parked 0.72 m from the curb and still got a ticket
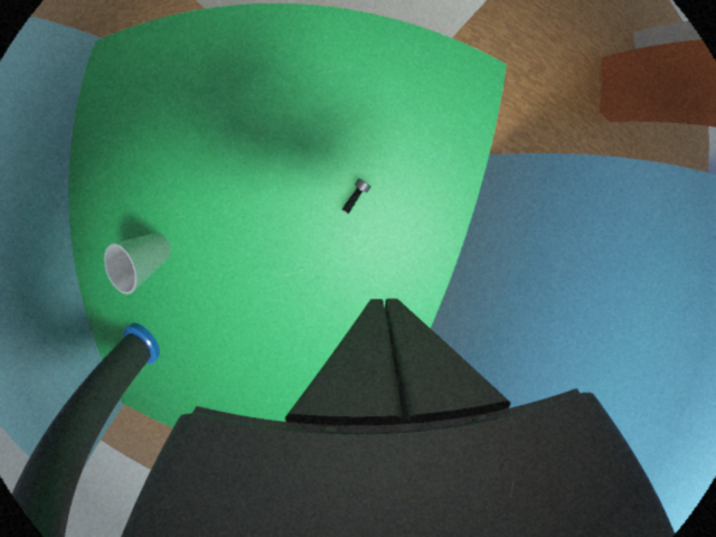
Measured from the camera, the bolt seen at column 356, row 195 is 0.289 m away.
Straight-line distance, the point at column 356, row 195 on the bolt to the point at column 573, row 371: 0.548 m.
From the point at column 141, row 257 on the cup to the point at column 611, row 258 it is 0.78 m.
